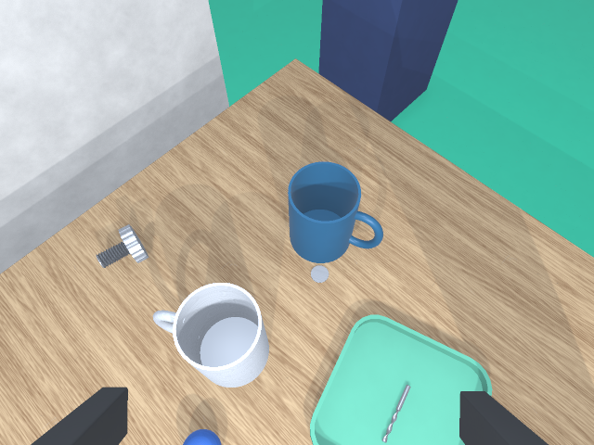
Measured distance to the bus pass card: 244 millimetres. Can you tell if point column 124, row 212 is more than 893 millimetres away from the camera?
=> nope
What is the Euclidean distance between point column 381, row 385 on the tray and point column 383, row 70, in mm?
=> Straight line: 1192 millimetres.
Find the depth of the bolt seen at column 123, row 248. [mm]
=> Its depth is about 522 millimetres.
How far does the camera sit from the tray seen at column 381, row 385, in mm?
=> Depth: 471 millimetres.
